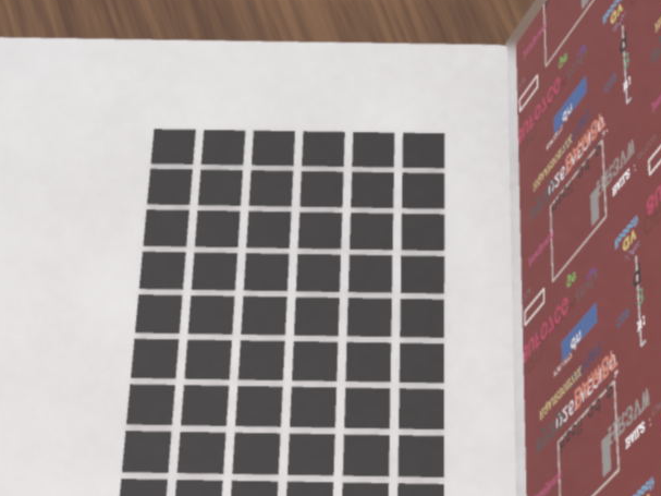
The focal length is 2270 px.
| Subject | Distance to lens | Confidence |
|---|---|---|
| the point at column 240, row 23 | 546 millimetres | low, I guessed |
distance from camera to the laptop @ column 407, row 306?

821 millimetres.

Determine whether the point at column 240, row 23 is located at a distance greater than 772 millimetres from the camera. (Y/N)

Y.

